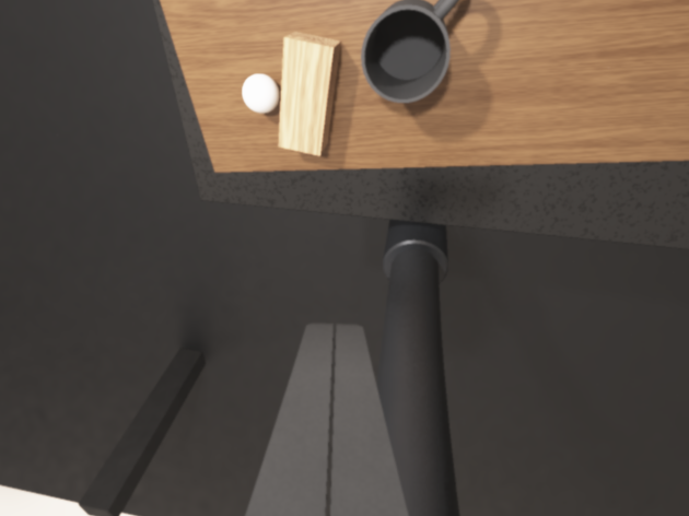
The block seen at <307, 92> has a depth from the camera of 39.9cm.
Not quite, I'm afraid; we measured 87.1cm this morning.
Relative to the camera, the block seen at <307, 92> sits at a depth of 87.1cm.
